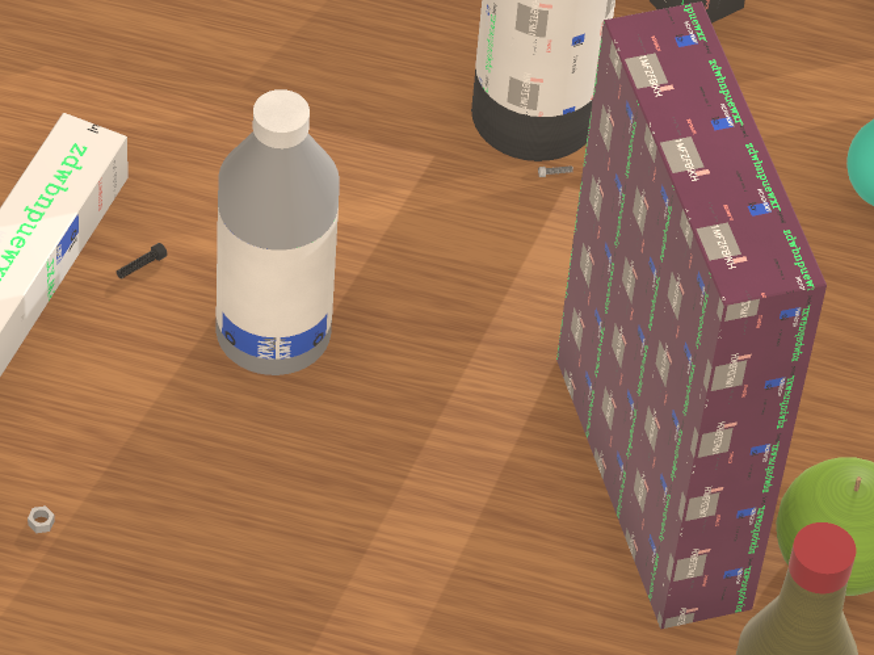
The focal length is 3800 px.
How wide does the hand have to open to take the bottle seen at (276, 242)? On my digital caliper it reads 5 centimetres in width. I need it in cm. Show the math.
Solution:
Real size ≈ 5.0 cm (from the question)
So the width is 5.0 cm.
